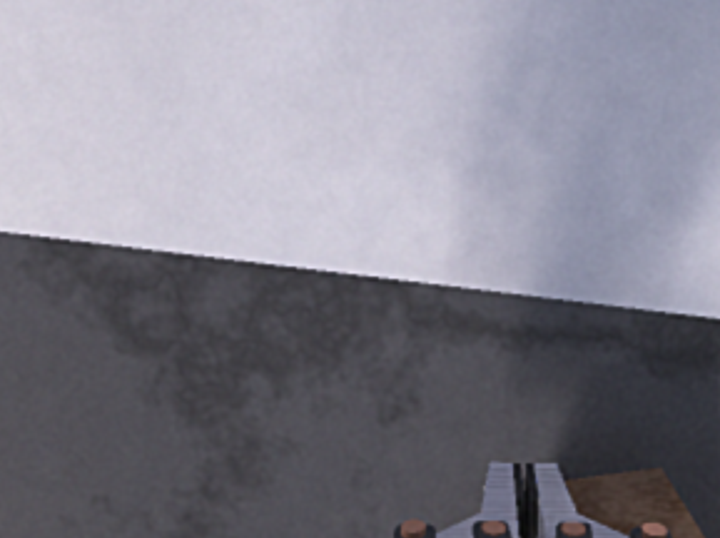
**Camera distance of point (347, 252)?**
17.9 cm

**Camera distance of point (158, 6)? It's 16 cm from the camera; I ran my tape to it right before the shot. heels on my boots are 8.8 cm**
16 cm

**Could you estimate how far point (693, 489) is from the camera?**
16.6 cm

